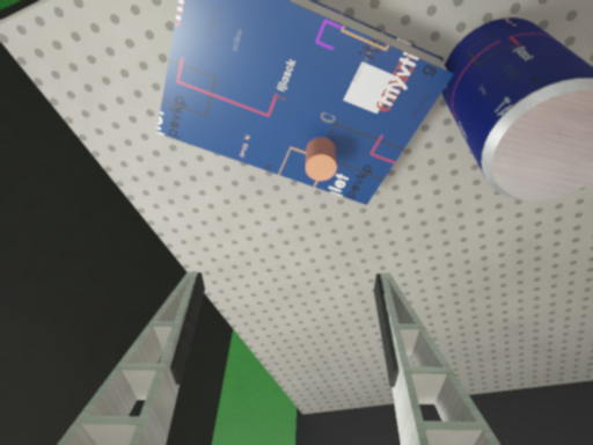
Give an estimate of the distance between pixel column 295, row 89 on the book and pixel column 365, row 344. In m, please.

Somewhere around 0.378 meters.

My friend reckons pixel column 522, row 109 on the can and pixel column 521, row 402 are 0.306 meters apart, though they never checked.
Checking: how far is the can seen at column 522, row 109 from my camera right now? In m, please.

The can seen at column 522, row 109 sits about 0.199 meters away.

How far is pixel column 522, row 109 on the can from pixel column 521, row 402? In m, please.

It comes to 0.548 meters.

